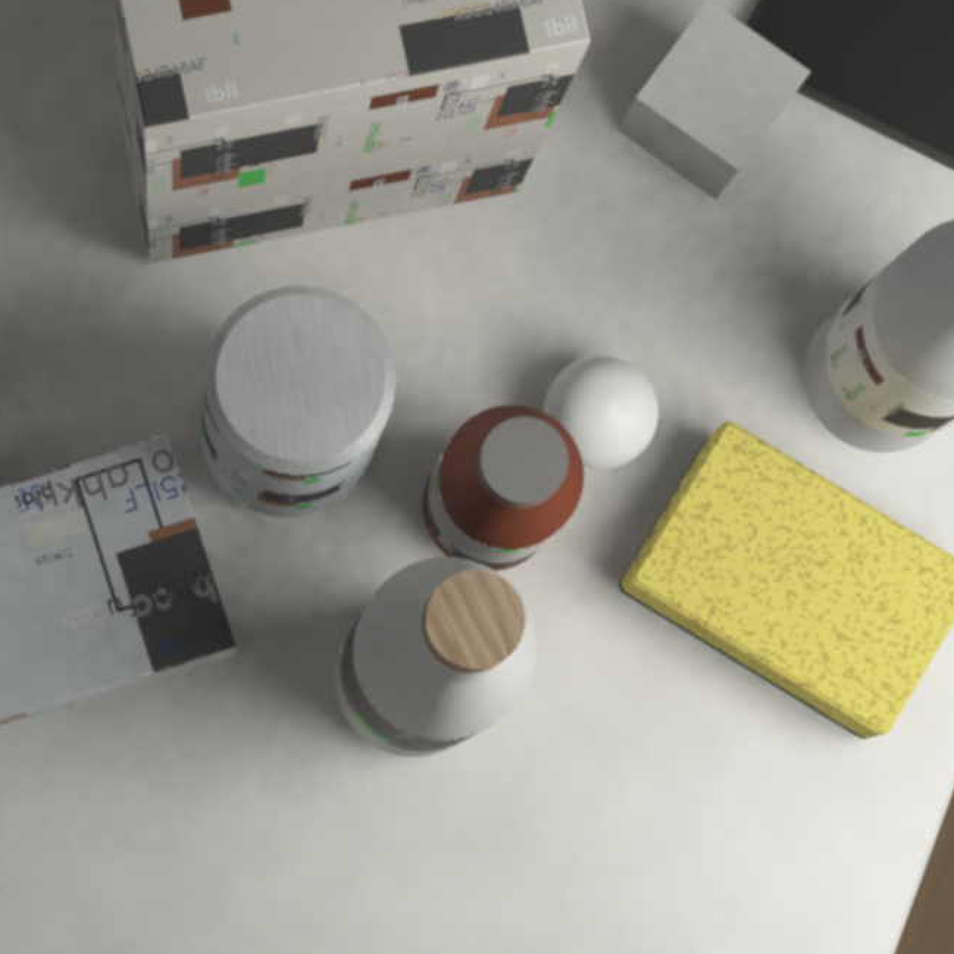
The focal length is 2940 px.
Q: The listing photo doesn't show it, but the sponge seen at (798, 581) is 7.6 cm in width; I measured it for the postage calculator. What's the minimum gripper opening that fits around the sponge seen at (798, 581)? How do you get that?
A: Real size = 7.6 cm, as given
So the width is 7.6 cm.
